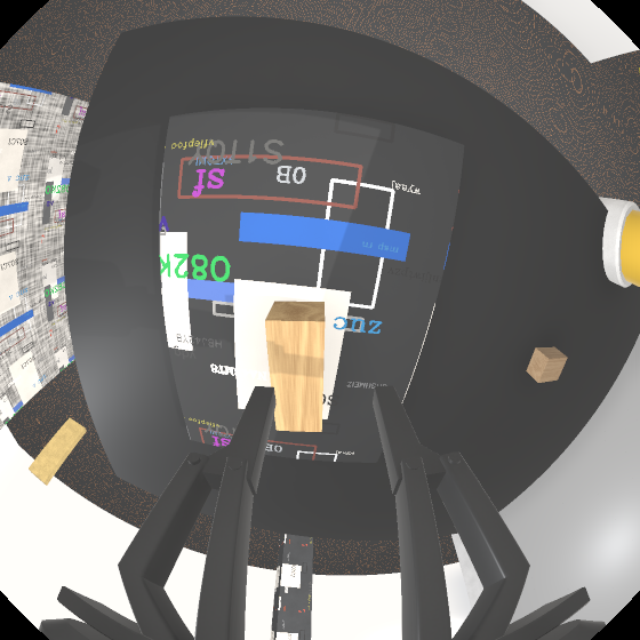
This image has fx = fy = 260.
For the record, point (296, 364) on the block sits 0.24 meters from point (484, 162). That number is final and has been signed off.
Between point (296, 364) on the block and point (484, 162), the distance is 0.24 meters.
